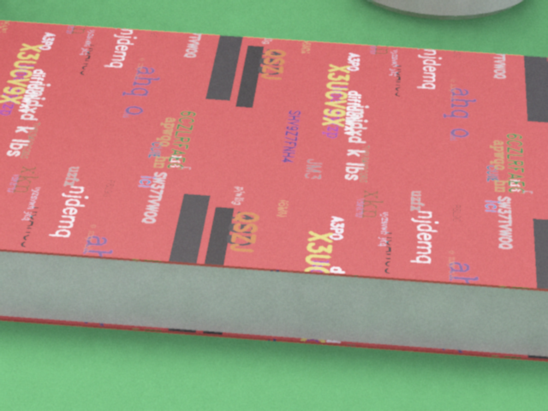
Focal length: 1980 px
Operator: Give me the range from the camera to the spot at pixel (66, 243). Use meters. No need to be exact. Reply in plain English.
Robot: Maybe 0.64 metres.
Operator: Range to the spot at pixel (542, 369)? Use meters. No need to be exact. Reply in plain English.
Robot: Maybe 0.64 metres.
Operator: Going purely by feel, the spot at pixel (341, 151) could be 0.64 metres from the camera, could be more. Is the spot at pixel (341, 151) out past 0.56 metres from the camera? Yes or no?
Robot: Yes.
